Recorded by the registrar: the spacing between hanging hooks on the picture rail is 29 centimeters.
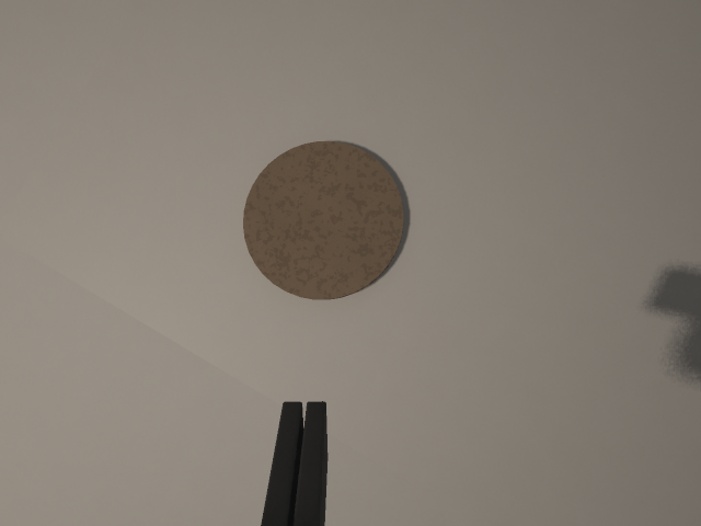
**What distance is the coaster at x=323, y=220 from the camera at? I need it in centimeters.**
27.4cm from the camera.

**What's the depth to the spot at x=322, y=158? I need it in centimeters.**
That's 28cm.

